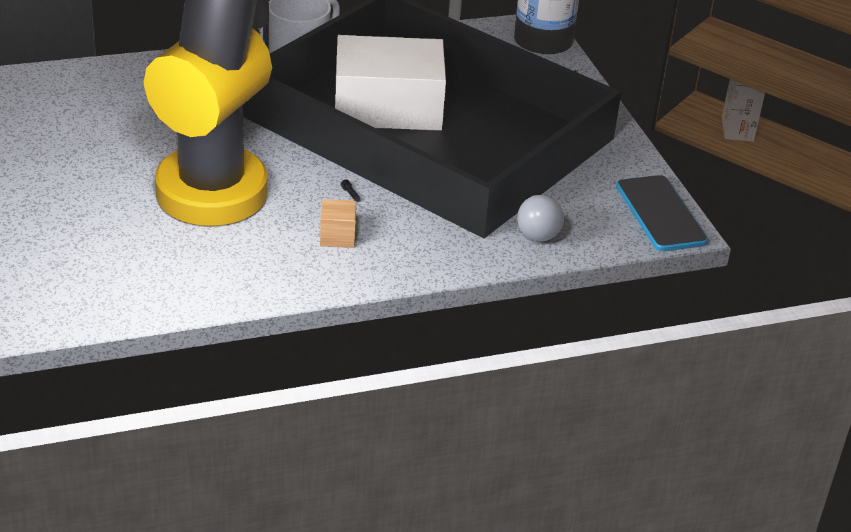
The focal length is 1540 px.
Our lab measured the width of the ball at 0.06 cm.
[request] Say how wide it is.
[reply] About 0.06 metres, going by the photo. Is 0.06 cm a typo?
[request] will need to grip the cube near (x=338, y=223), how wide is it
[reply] 0.04 metres
